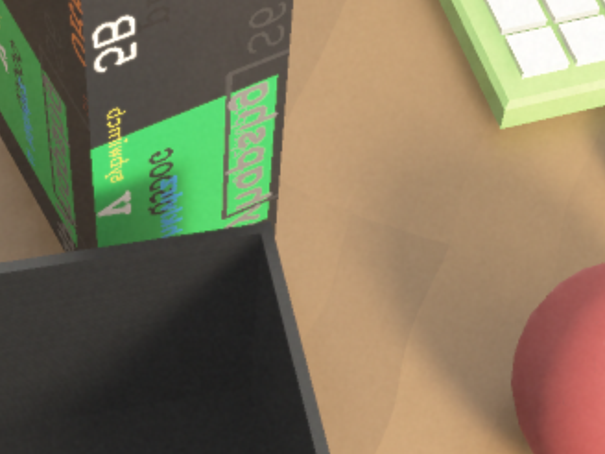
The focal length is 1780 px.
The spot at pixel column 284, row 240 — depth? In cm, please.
The depth of the spot at pixel column 284, row 240 is 56.1 cm.
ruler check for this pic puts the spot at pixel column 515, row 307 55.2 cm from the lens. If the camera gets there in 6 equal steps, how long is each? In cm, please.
That comes to 9.2 cm.
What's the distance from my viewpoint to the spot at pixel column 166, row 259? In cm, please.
The z-distance from the camera to the spot at pixel column 166, row 259 is 46 cm.
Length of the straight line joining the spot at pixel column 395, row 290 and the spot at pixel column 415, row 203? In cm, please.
Measured point to point, the spot at pixel column 395, row 290 and the spot at pixel column 415, row 203 are 3.4 cm apart.
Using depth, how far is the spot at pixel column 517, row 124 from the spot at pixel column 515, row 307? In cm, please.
The Euclidean distance from the spot at pixel column 517, row 124 to the spot at pixel column 515, row 307 measures 6.9 cm.
